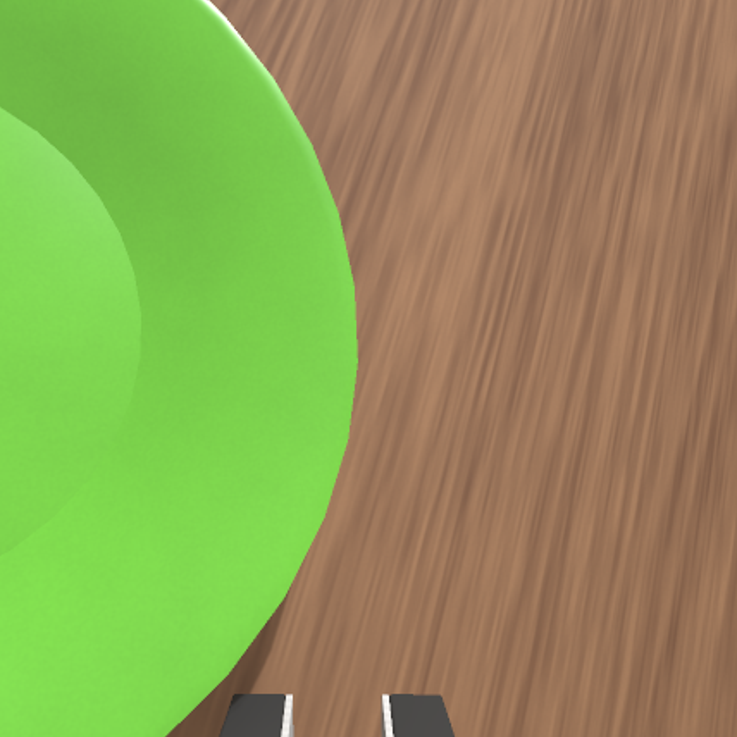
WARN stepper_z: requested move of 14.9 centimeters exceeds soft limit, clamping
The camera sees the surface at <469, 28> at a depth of 20.5 centimeters.
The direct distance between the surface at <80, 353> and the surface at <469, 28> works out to 13.3 centimeters.
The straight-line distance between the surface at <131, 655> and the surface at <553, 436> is 10.6 centimeters.
